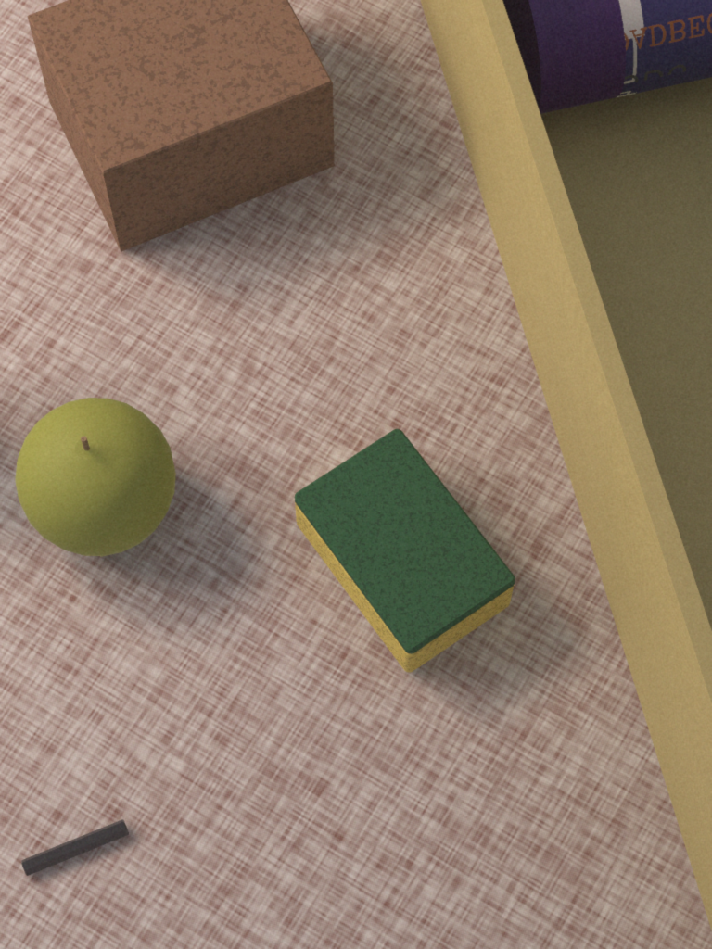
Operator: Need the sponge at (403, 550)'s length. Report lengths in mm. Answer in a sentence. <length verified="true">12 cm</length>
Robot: The longest visible dimension of the sponge at (403, 550) is 120 millimeters.
